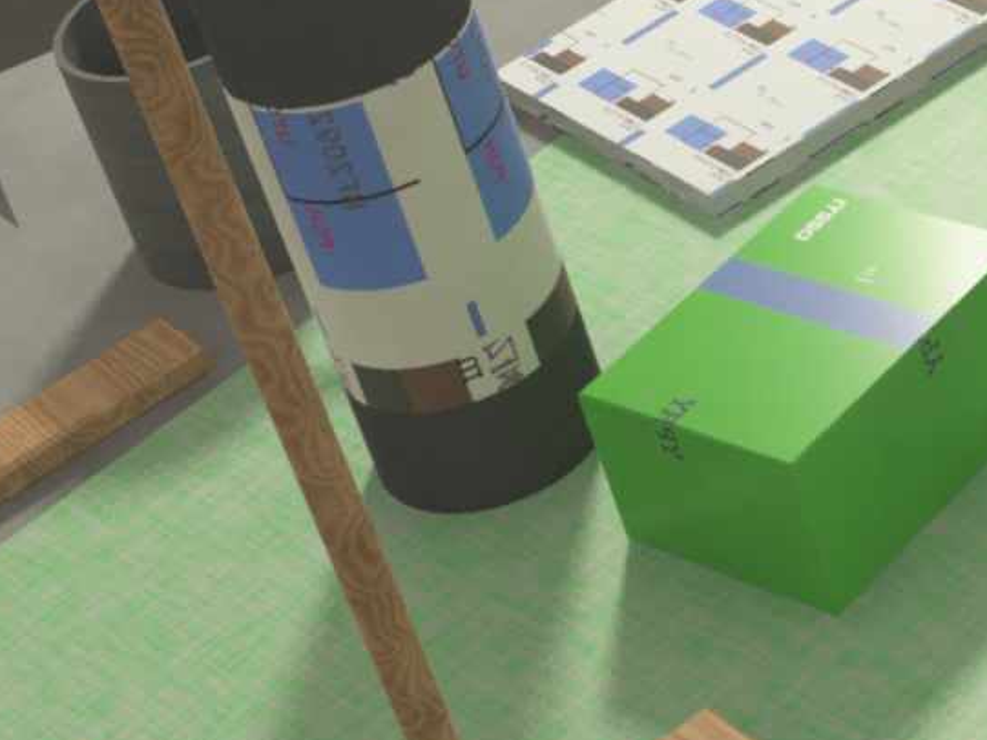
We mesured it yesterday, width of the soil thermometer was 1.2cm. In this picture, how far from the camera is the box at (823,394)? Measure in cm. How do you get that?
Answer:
Physical span ≈ 13.1 cm
Edge pixels: (662, 551), (983, 230)
Apparent span = √((983 − 662)² + (551 − 230)²) = 454 px
Focal length ≈ 3340 px
Depth = focal length × physical span ÷ apparent span = 3340 × 13.1 ÷ 454 = 96.4 cm
